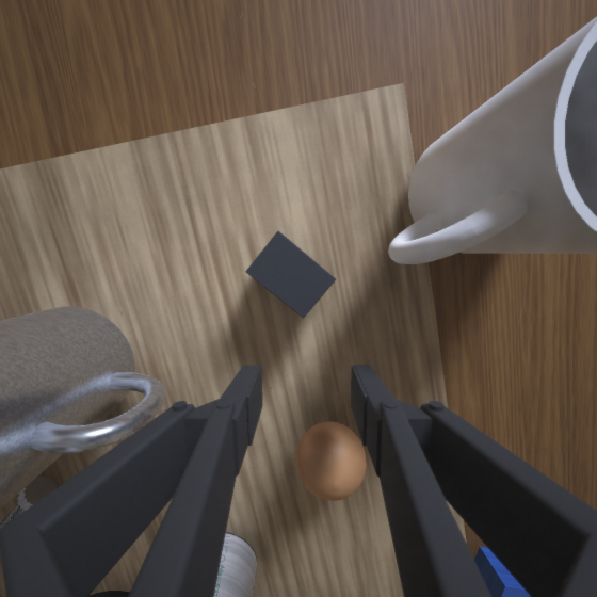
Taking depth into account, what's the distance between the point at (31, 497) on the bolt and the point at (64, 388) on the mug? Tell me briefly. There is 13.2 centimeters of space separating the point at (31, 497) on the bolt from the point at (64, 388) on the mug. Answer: I'll go with the given 13.2 centimeters.
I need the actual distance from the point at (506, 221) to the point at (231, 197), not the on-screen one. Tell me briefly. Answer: 15.5 centimeters
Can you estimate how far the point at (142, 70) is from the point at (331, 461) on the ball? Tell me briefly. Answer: It comes to 27 centimeters.
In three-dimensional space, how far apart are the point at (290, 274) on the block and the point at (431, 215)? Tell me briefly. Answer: It comes to 9 centimeters.
